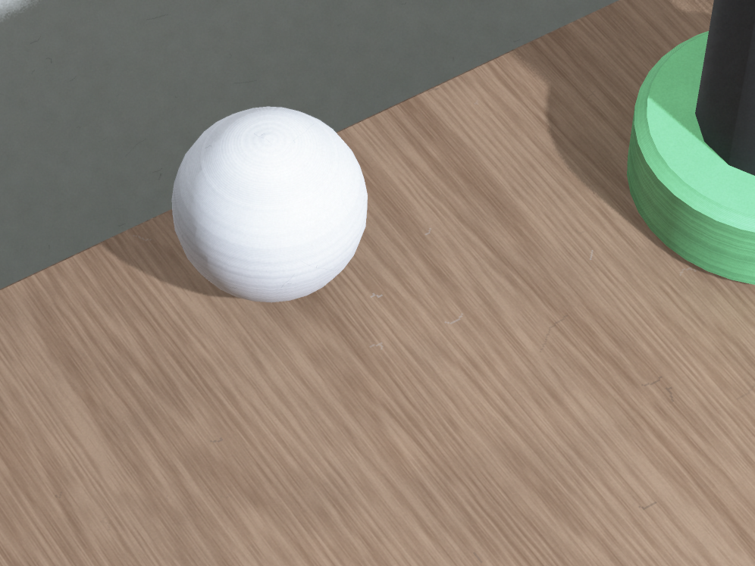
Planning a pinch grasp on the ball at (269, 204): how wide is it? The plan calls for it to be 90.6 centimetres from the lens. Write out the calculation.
Depth ≈ 96.0 cm
Opposite edges: (172, 204), (366, 204)
Apparent size = 366 − 172 = 194 px
Focal length ≈ 2860 px
Real size = depth × apparent size ÷ focal length = 96.0 × 194 ÷ 2860 = 6.5 cm
